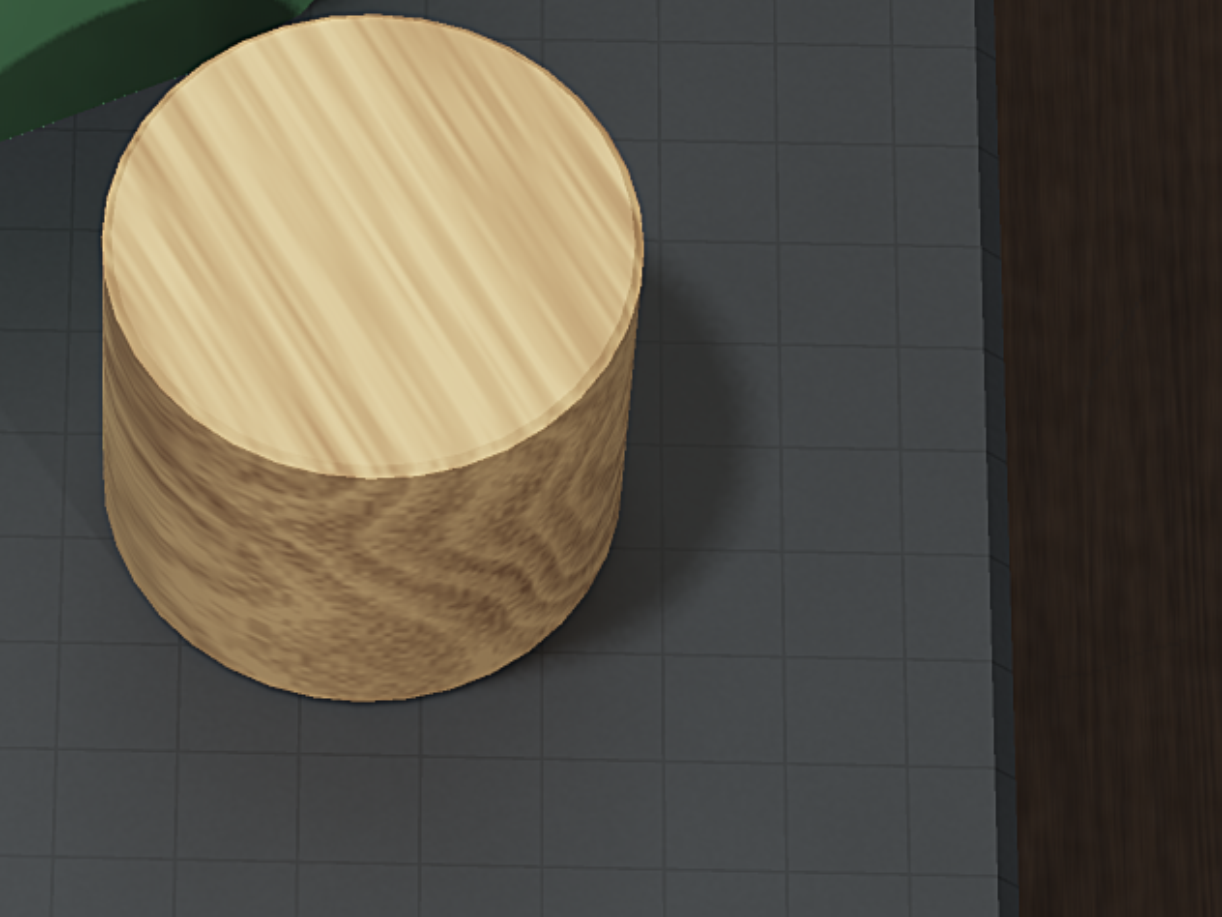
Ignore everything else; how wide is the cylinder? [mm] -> around 45 millimetres
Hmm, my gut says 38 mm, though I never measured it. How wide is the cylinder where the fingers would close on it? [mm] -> around 45 millimetres
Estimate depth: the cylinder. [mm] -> around 774 millimetres
